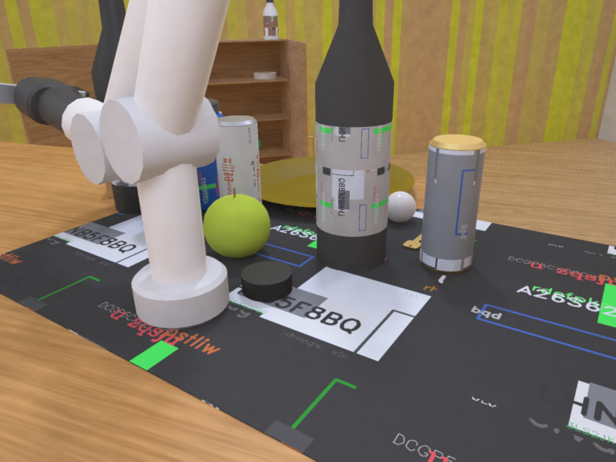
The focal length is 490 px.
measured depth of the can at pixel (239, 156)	23 inches.
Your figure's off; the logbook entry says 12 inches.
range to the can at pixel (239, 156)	12 inches.
